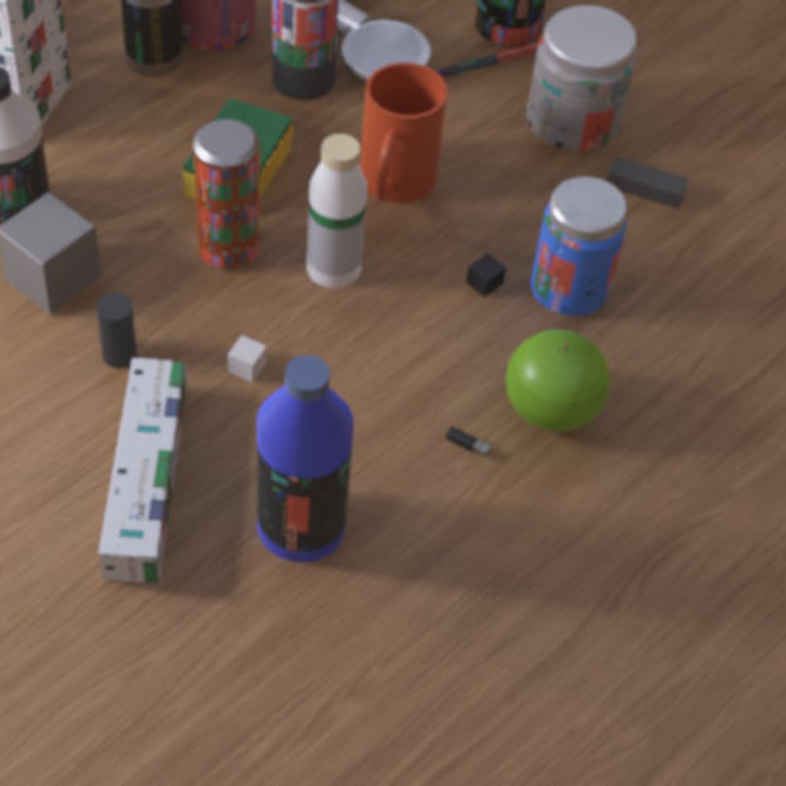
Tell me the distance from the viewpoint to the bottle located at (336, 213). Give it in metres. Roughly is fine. 1.3 meters
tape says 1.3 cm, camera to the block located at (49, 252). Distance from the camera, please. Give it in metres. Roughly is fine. 1.3 cm can't be right. It looks like about 1.3 meters.
